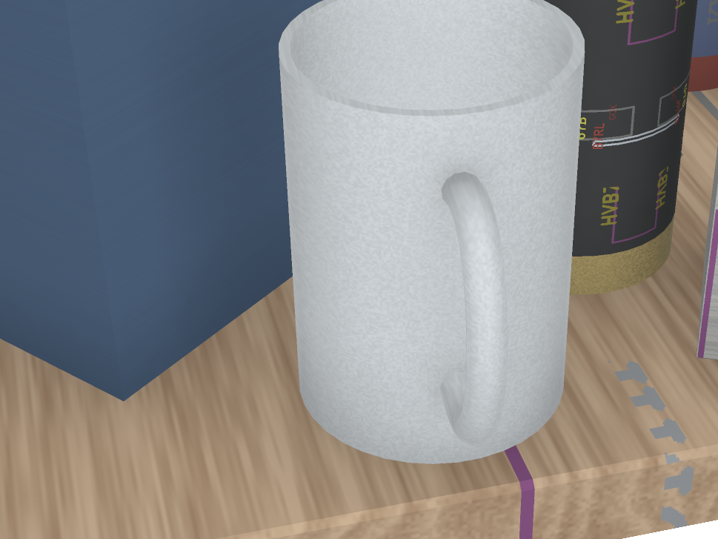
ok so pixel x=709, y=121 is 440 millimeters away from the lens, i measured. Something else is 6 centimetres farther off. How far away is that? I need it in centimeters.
50
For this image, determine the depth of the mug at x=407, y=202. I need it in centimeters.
28.7
